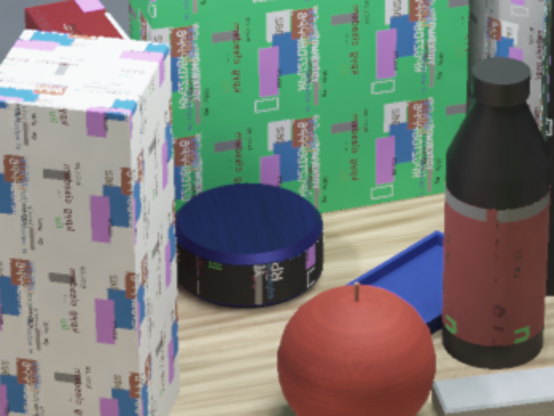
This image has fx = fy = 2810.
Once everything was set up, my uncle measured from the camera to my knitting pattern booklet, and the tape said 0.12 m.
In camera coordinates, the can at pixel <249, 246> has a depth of 1.54 m.
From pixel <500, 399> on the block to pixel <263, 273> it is 0.16 m.
